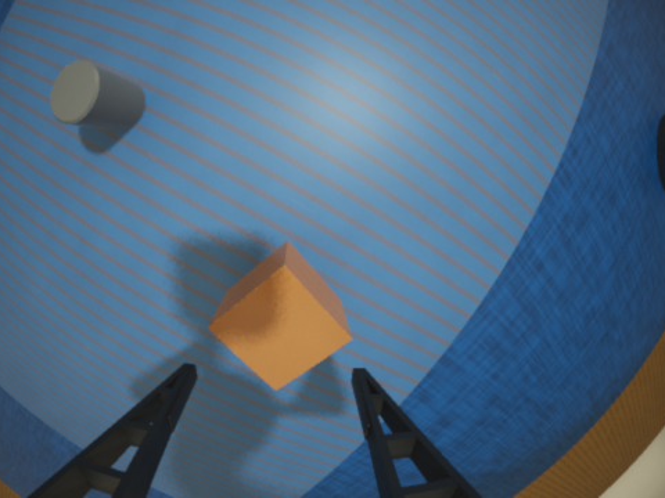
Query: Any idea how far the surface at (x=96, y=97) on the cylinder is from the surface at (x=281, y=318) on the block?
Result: 13.6 cm
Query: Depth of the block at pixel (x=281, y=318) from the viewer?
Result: 14.3 cm
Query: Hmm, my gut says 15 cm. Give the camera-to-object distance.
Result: 14.3 cm
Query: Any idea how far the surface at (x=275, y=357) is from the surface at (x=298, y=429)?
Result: 11.6 cm
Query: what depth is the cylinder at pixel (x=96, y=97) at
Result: 10.5 cm
